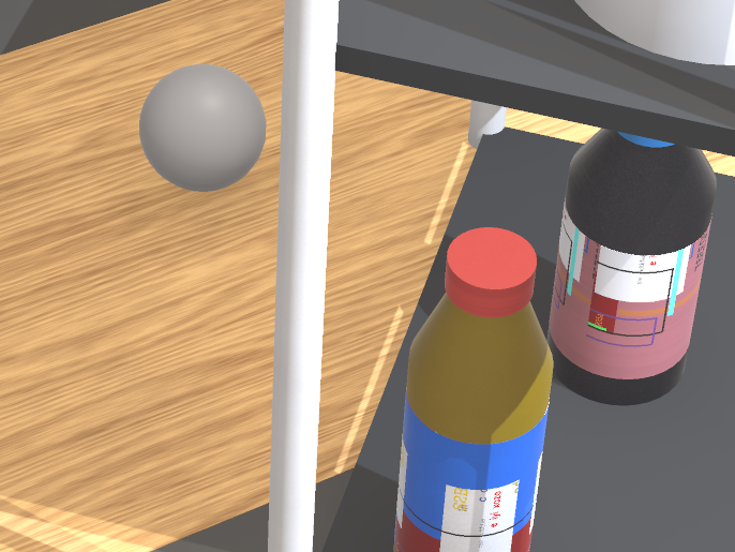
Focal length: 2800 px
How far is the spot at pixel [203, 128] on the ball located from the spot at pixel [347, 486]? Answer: Estimated: 0.18 m.
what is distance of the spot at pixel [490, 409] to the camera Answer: I'd estimate 0.946 m.
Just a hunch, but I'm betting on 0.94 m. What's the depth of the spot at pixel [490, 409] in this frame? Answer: It's 0.946 m away.
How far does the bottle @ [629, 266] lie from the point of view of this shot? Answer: Roughly 1.053 m.
